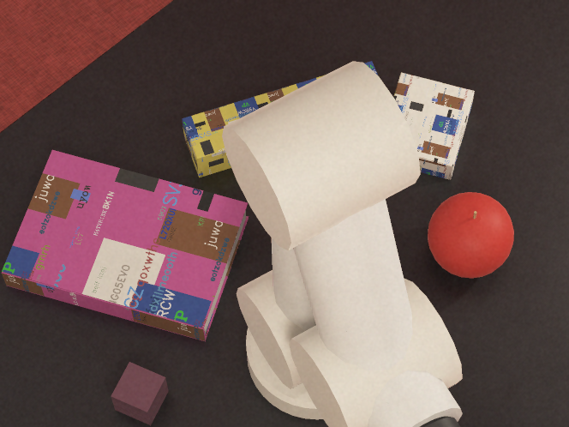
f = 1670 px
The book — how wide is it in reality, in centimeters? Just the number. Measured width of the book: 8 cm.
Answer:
8
